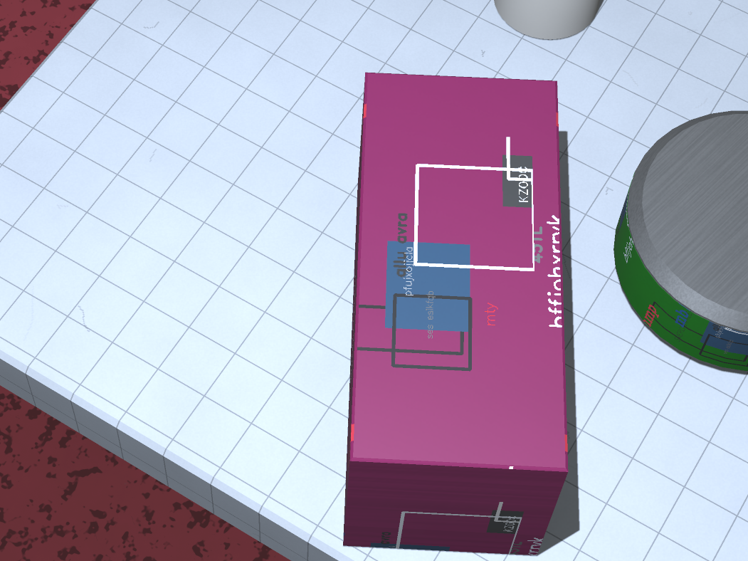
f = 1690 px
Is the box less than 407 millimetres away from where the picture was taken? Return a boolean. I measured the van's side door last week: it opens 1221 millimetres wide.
false

